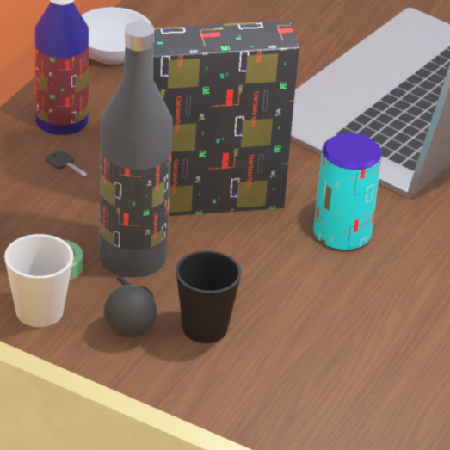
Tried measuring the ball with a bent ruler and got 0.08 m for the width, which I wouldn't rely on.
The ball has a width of 0.06 m.
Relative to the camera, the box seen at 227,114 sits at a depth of 2.19 m.
